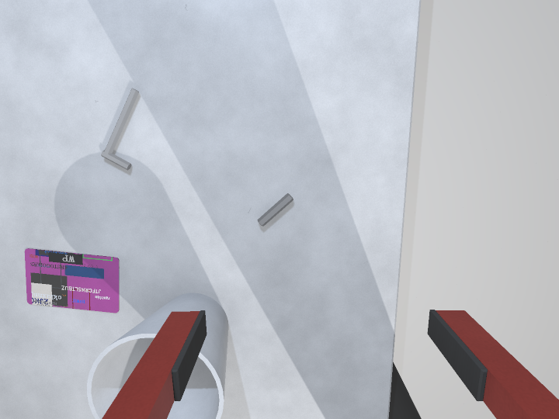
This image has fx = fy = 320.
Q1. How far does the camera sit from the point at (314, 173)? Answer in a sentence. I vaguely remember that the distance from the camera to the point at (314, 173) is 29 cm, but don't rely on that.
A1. The camera is 27 cm from the point at (314, 173).

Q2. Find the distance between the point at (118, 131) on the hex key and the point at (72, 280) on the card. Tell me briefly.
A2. roughly 14.4 cm

